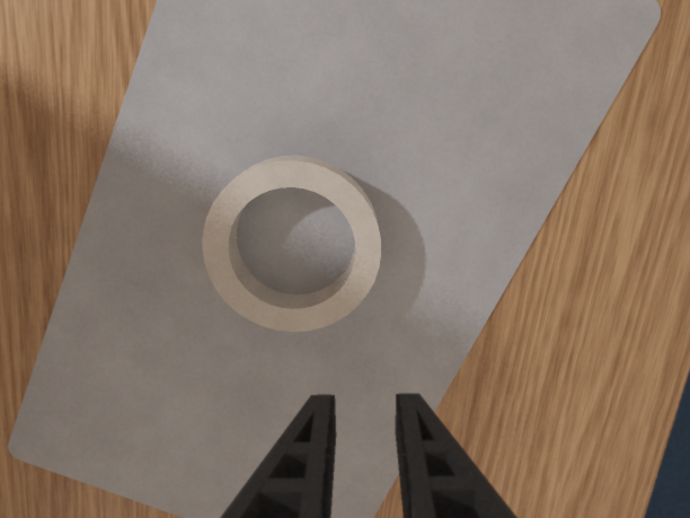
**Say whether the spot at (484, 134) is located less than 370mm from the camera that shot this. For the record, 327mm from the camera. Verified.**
Yes.

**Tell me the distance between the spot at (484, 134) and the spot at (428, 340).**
140mm

